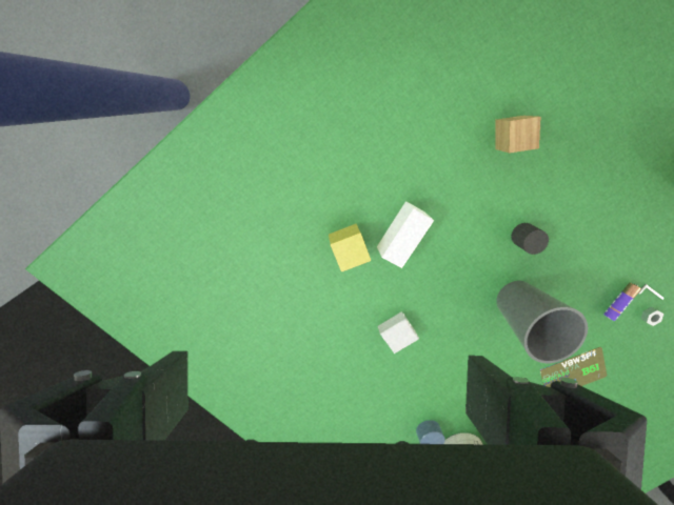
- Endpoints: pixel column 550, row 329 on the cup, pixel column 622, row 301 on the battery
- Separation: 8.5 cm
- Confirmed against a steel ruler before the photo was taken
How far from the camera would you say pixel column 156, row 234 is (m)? Approx. 0.303 m
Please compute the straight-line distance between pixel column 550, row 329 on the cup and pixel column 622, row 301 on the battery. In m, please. 0.085 m
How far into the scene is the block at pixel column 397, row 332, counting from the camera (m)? Approx. 0.336 m
